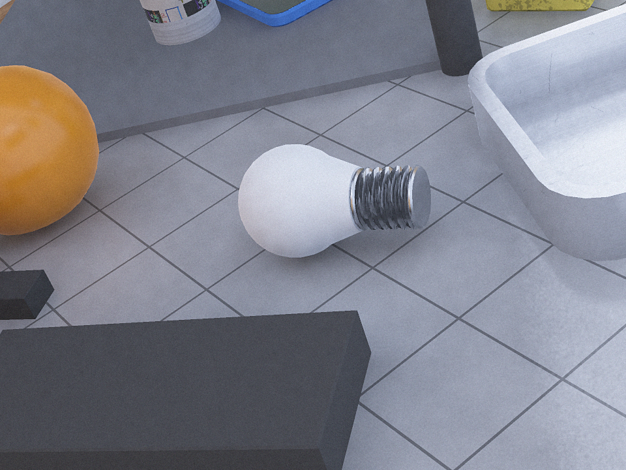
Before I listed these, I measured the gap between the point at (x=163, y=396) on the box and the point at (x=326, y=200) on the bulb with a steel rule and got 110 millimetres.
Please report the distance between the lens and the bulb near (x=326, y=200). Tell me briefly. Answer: It's 460 millimetres away.
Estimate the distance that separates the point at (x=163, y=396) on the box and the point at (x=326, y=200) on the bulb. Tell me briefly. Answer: The stated value is 110 millimetres.
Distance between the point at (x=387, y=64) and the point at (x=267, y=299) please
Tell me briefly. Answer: I get 185 millimetres.
